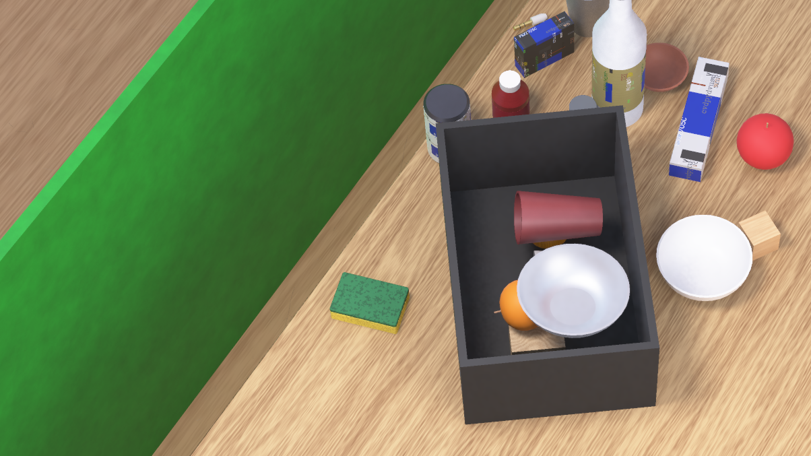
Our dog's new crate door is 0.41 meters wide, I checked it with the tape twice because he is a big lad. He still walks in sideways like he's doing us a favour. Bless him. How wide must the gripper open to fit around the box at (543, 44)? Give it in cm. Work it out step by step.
Depth ≈ 348.0 cm
Edge pixels: (514, 59), (573, 29)
Apparent span = sqrt((573 - 514)^2 + (59 - 29)^2) = 66 px
Focal length ≈ 2370 px
Physical span = depth * apparent span / focal length = 348.0 * 66 / 2370 = 9.7 cm
